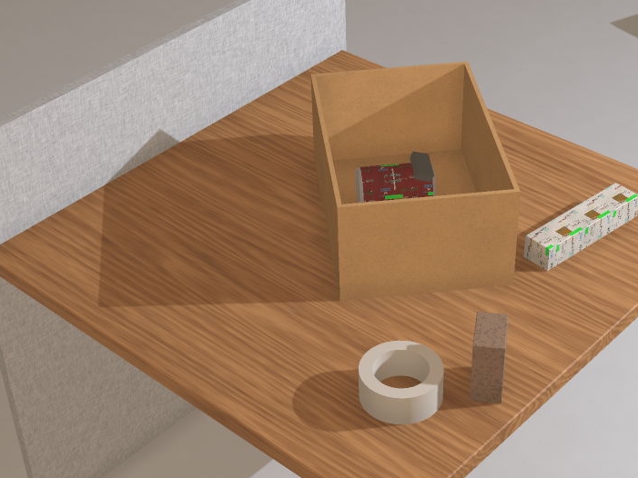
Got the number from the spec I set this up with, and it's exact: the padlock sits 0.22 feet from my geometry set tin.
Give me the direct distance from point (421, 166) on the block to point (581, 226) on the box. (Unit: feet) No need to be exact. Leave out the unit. 1
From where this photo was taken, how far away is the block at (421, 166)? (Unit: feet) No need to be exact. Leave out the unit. 7
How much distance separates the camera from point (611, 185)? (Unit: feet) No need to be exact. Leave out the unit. 7
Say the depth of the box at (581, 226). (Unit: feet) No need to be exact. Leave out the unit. 6
